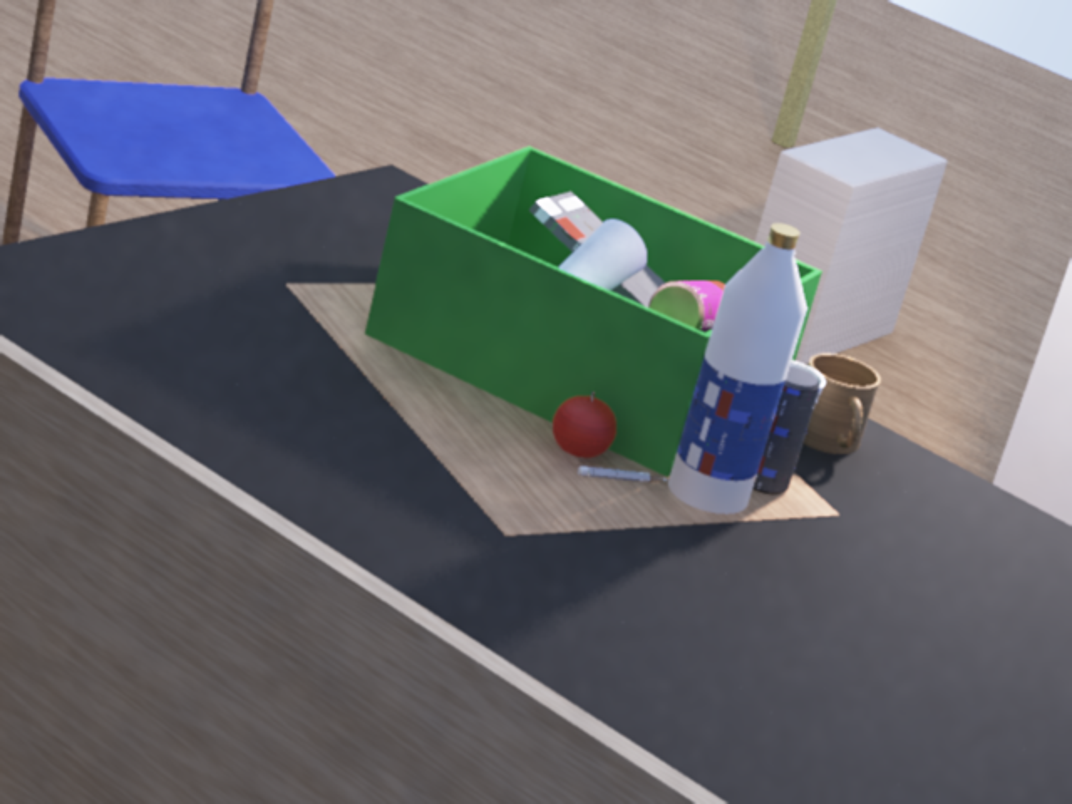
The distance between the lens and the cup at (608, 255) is 281 cm.
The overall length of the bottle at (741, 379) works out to 32 cm.
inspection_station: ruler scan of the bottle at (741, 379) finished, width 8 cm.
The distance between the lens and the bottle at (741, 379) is 249 cm.
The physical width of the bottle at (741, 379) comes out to 8 cm.
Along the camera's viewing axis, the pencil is 256 cm out.
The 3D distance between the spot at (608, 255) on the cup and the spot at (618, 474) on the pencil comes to 24 cm.
